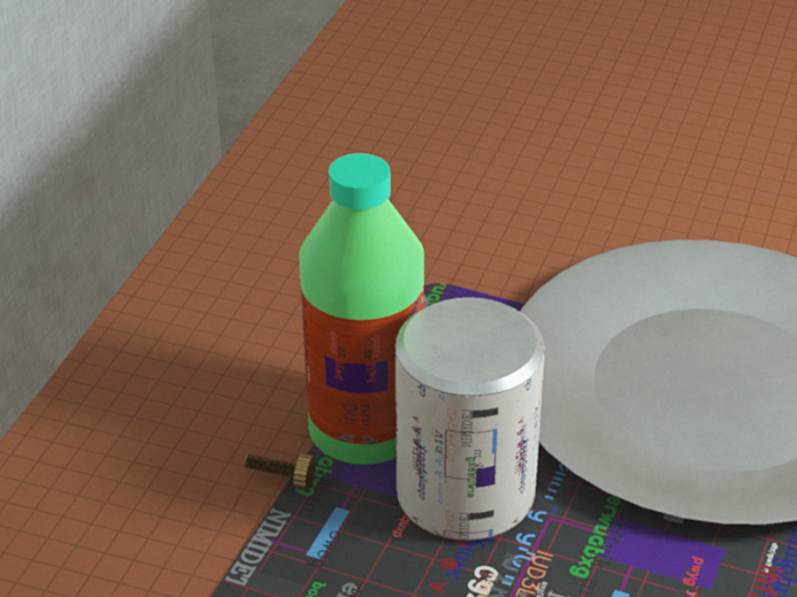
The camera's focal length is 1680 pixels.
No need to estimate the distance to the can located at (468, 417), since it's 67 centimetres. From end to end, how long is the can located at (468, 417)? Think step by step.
Depth ≈ 67.0 cm (as stated)
Endpoints: (469, 298), (469, 539)
Size in pixels = 539 − 298 = 241 px
Real size = depth × size in pixels / focal length = 67.0 × 241 / 1680 = 9.6 cm
